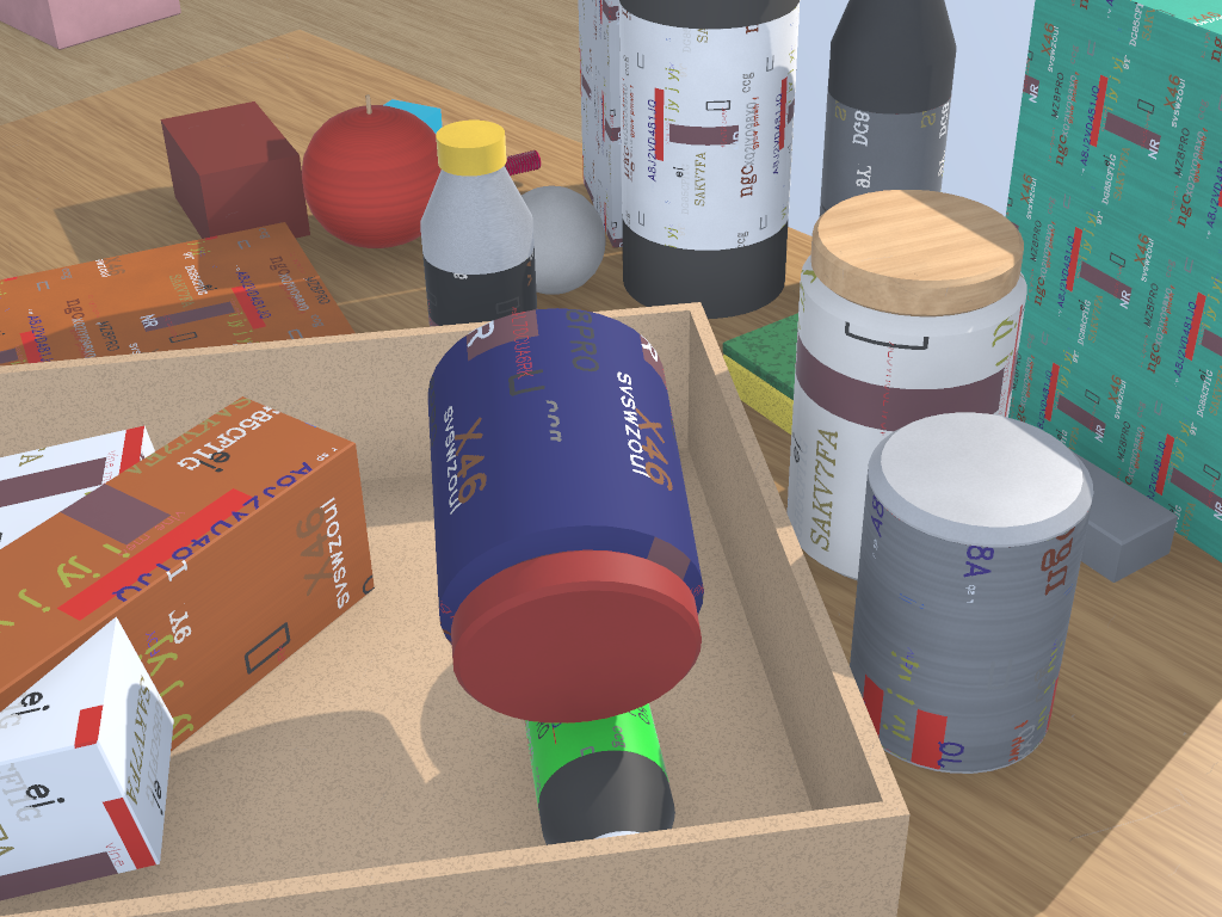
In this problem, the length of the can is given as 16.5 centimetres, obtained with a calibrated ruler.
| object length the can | 16.5 centimetres |
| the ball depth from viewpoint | 108.2 centimetres |
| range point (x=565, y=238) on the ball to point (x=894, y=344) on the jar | 36.5 centimetres |
